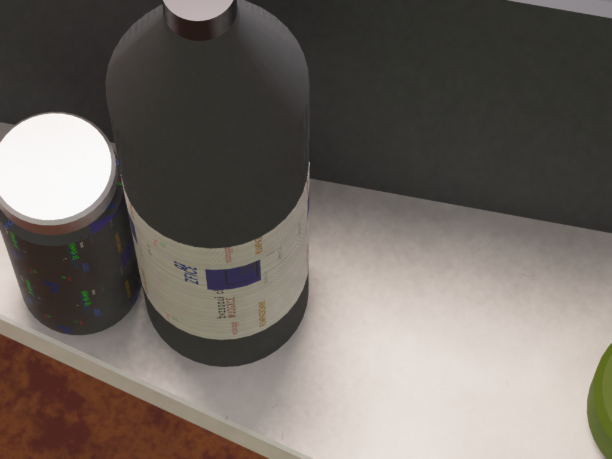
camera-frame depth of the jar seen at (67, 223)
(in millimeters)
949 millimetres

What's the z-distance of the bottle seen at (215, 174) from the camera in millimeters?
857 millimetres

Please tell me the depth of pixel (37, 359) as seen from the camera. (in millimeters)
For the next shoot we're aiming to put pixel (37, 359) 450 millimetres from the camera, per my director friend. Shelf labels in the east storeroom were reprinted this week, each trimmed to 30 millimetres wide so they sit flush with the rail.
1887 millimetres

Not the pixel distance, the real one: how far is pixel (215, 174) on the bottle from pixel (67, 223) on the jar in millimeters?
119 millimetres

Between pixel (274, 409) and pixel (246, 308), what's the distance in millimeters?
83 millimetres

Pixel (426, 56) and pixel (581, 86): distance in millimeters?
75 millimetres

